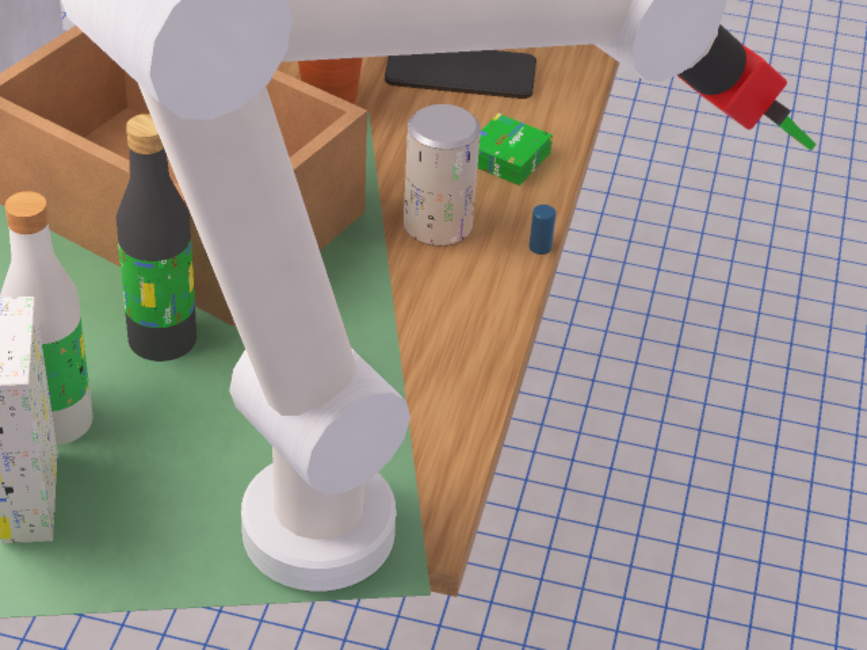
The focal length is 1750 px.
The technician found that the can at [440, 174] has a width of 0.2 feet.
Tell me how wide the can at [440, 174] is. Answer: 0.2 feet
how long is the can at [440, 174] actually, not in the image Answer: About 0.4 feet
